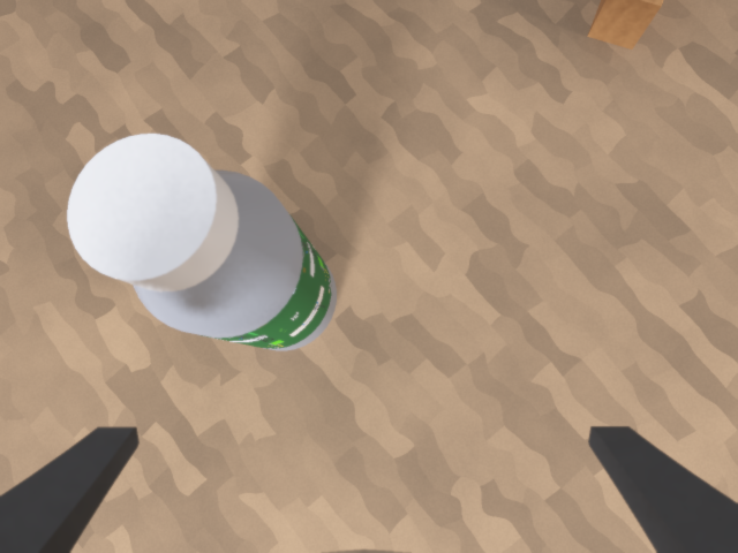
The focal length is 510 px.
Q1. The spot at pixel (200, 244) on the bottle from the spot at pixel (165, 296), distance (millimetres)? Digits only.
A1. 25

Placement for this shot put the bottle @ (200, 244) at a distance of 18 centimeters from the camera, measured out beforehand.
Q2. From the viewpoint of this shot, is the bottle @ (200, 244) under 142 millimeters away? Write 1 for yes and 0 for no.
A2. 0

